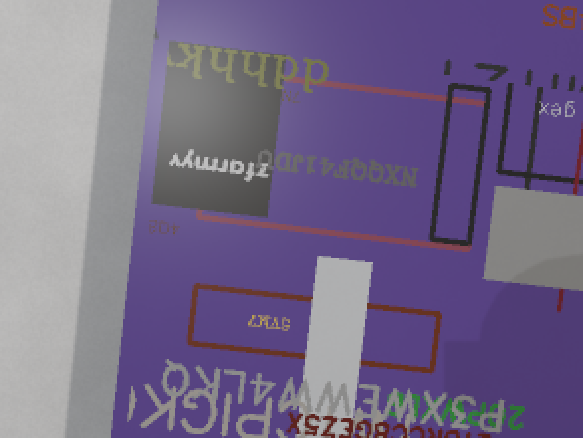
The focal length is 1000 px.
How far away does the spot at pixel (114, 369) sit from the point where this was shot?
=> 24.9 cm
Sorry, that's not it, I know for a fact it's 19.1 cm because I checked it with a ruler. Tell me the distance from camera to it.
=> 19.1 cm
